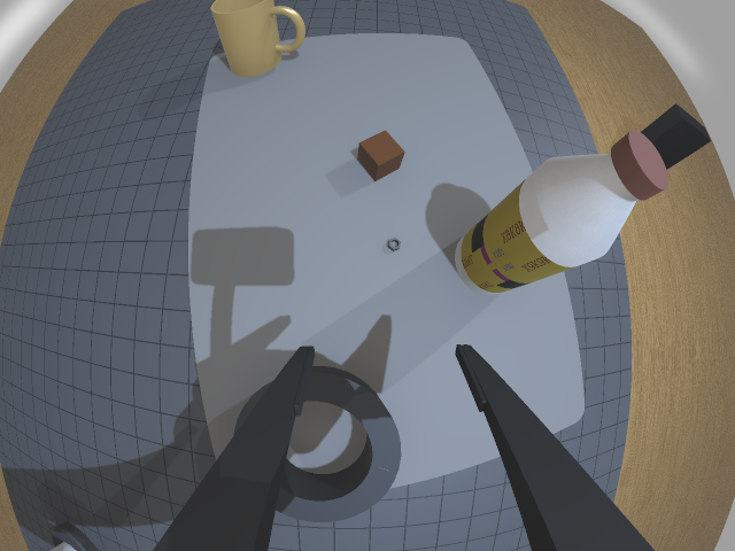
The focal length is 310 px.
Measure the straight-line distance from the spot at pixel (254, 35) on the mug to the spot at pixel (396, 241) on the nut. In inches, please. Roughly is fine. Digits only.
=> 11
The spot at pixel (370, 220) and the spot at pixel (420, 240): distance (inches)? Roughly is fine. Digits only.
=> 2
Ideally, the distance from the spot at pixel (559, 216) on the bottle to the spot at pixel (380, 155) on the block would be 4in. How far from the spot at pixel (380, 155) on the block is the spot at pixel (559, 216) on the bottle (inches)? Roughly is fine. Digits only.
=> 6
